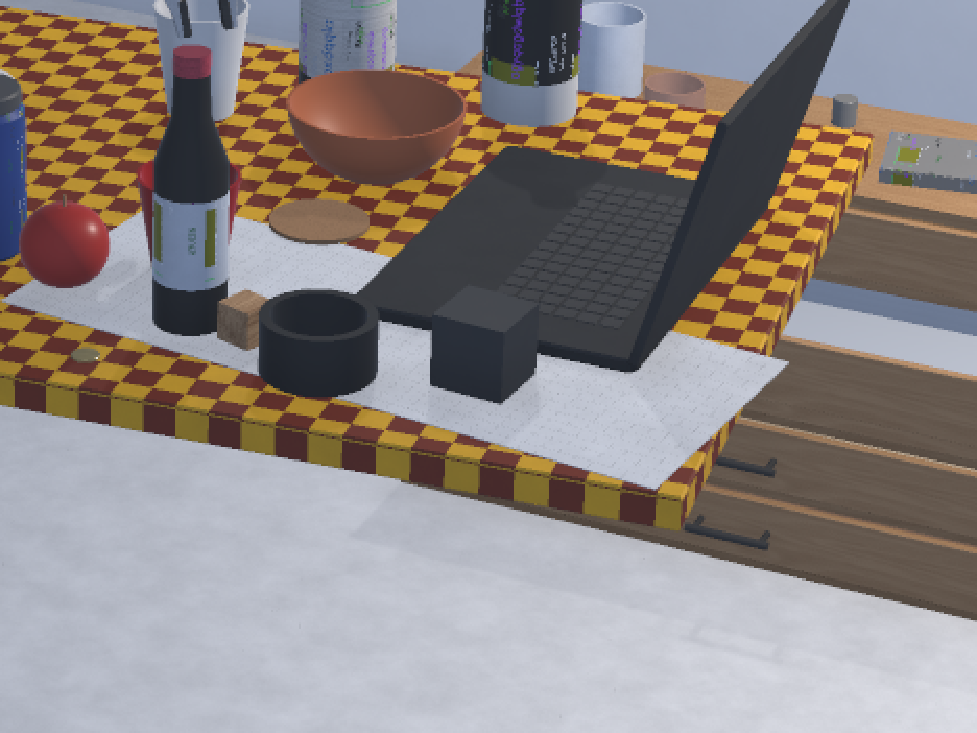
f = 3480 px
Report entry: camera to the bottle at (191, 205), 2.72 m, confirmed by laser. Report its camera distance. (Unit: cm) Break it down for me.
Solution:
Distance ≈ 272.0 cm (as stated)
There's nothing to calculate: the depth is 272.0 cm.
